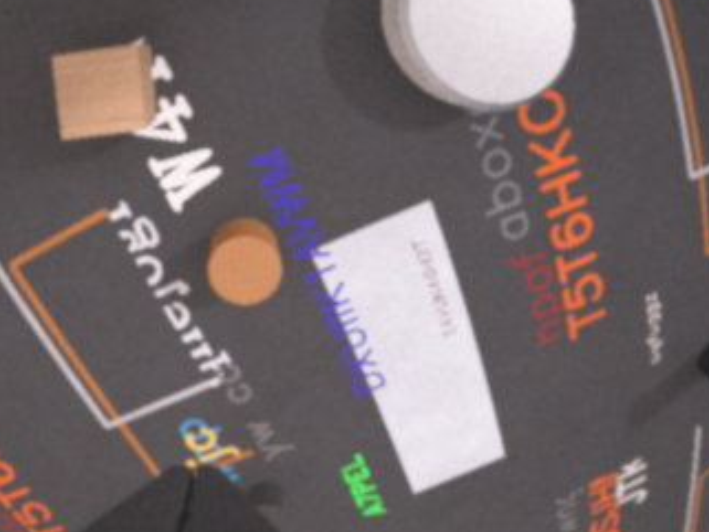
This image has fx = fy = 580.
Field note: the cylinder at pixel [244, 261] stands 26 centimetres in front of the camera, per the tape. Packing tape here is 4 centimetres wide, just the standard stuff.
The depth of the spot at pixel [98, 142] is 25 centimetres.
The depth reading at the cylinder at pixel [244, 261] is 26 centimetres.
